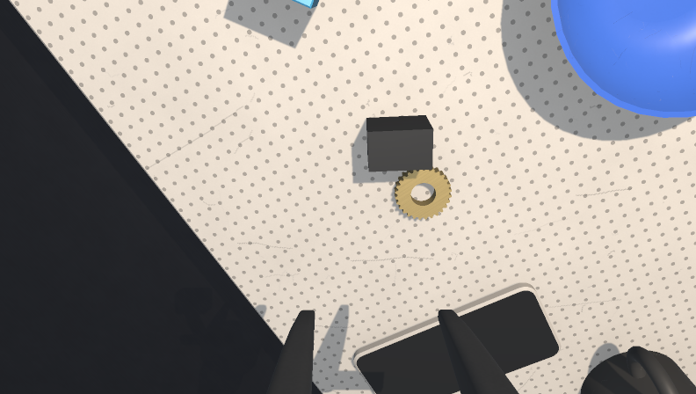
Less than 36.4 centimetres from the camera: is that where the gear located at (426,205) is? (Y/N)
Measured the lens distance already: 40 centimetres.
N

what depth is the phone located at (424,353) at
about 46.6 centimetres

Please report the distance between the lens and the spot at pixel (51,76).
about 133.3 centimetres

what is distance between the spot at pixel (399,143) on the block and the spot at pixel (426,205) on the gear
about 7.7 centimetres

